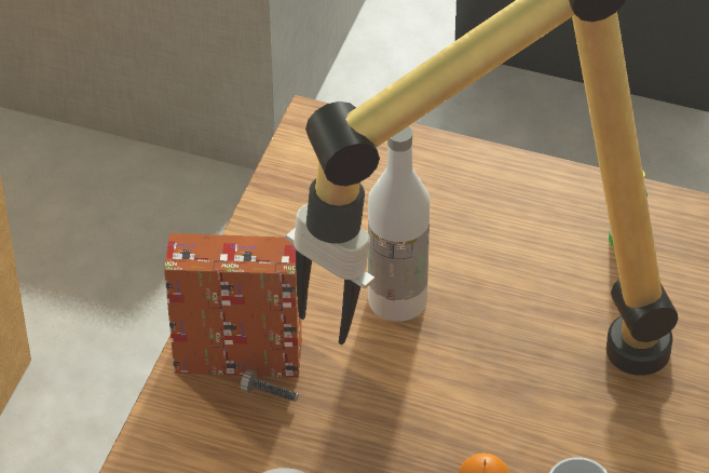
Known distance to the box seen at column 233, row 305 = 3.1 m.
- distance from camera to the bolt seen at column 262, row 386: 3.17 m
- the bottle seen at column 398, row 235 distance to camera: 3.14 m
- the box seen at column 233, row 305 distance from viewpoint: 3.1 m
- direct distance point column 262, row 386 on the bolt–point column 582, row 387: 0.43 m
